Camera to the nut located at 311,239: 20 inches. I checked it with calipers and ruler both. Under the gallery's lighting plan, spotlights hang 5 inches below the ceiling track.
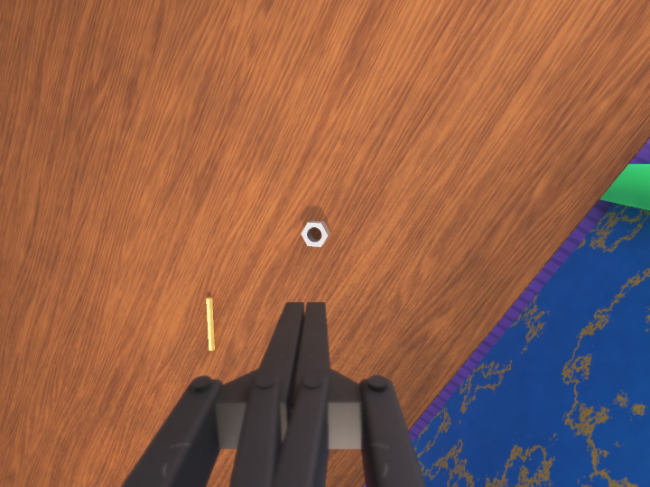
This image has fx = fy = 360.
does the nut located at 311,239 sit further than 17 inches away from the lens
Yes
